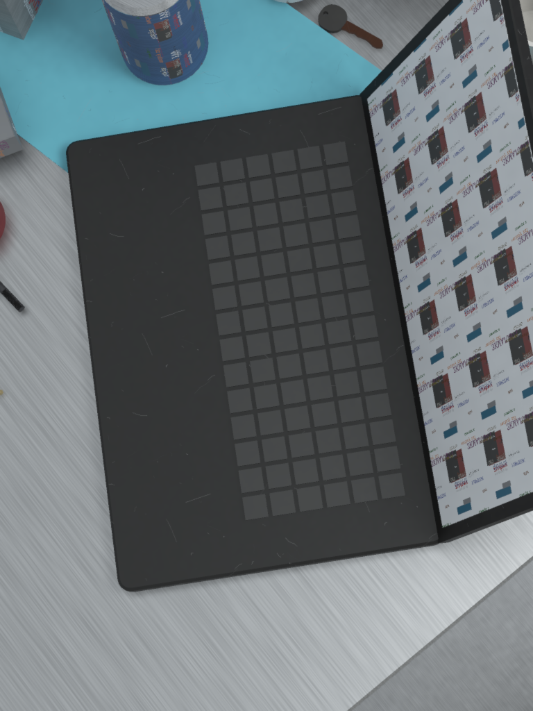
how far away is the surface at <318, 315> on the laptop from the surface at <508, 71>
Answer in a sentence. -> Measured in 3D, the distance from the surface at <318, 315> on the laptop to the surface at <508, 71> is 0.235 meters.
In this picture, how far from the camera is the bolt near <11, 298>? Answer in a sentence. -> The bolt near <11, 298> has a depth from the camera of 1.108 meters.
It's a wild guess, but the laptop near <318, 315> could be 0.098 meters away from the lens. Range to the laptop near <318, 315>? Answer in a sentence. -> The z-distance from the camera to the laptop near <318, 315> is 1.082 meters.
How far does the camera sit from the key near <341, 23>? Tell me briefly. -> The key near <341, 23> sits 1.147 meters from the camera.
